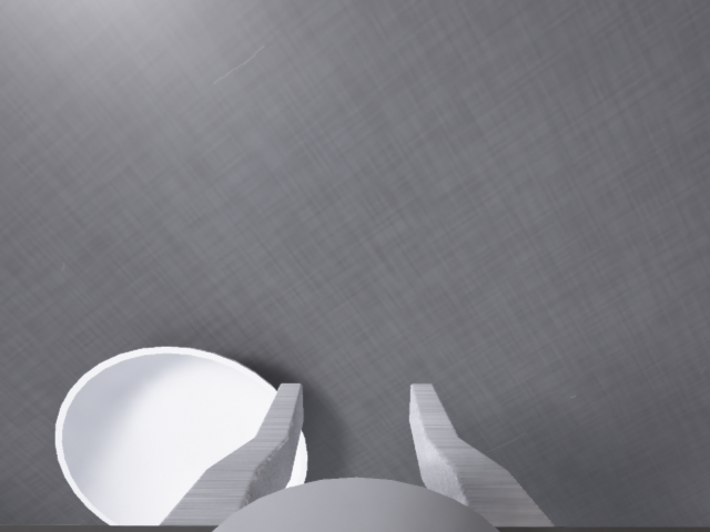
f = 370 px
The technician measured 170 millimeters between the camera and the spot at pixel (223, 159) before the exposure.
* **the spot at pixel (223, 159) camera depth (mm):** 170
